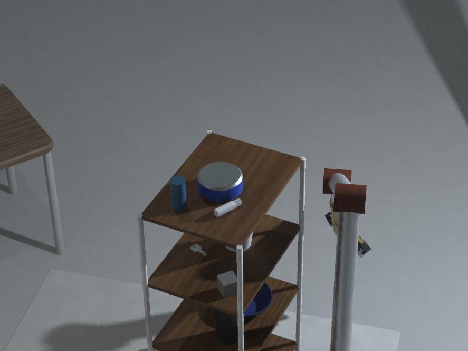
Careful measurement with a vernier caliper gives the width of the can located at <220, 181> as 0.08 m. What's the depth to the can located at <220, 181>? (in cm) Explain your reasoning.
True span = 8.0 cm, as given
Edge pixels: (197, 182), (242, 182)
Span in pixels = 242 - 197 = 45 px
Focal length ≈ 1270 px
Distance = focal length × true span / span in pixels = 1270 × 8.0 / 45 = 225.8 cm
